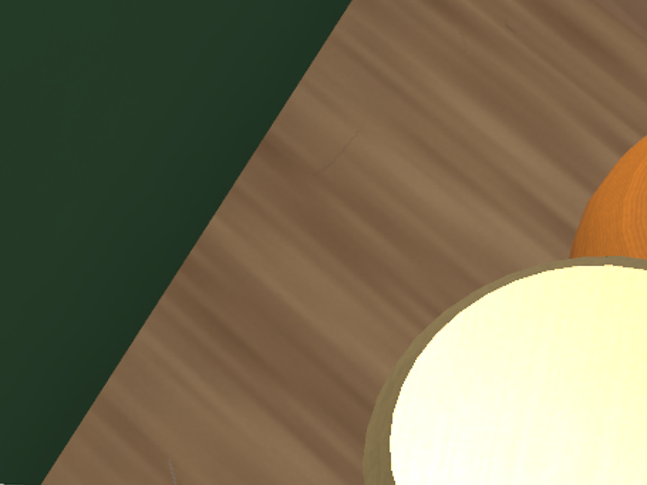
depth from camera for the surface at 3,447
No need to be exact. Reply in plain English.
0.56m from the camera.
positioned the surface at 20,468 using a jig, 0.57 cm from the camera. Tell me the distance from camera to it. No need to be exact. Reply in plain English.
It looks closer to 0.57m, so I'd double-check that 0.57 cm.
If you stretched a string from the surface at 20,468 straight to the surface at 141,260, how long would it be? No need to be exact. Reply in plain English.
About 0.04m apart.
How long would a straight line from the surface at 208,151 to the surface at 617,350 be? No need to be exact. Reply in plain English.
Approximately 0.19m.
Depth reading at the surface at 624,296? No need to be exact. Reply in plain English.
Maybe 0.42m.
